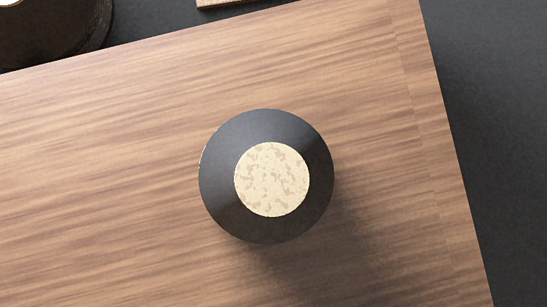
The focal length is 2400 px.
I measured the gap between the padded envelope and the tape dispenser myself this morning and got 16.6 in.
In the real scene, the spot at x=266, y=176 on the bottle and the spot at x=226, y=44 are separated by 9.4 in, point to point.
